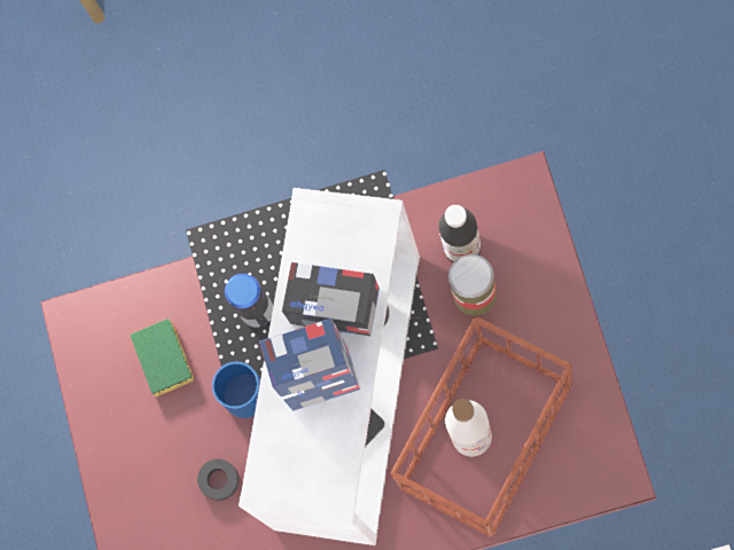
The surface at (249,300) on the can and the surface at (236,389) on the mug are 0.17 meters apart.
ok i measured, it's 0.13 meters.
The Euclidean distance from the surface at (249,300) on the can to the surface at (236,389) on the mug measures 0.13 meters.
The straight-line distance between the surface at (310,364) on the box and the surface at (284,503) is 0.18 meters.
